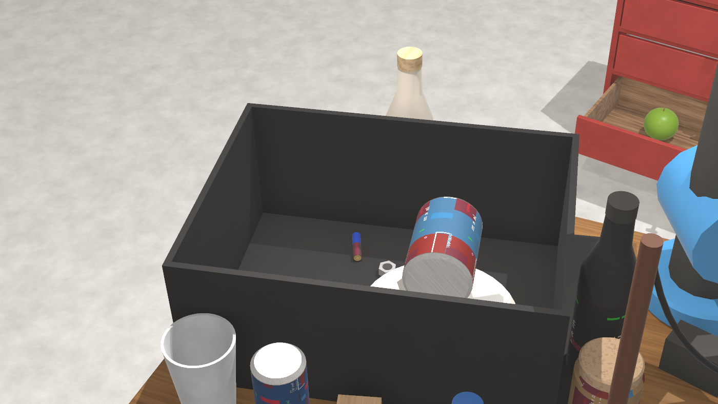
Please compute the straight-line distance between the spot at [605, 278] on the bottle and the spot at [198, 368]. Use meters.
0.41 metres

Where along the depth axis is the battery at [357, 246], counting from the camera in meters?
1.241 metres

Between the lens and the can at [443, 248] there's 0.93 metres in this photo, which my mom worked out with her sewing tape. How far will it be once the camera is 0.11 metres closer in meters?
0.82 metres

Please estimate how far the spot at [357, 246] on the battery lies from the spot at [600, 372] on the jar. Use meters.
0.35 metres

